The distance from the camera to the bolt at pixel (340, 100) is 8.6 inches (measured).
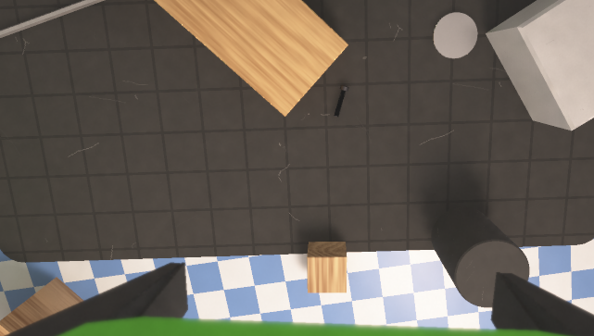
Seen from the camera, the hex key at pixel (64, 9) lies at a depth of 8.6 inches.
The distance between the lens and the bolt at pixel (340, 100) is 8.6 inches.
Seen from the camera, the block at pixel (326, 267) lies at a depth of 8.7 inches.
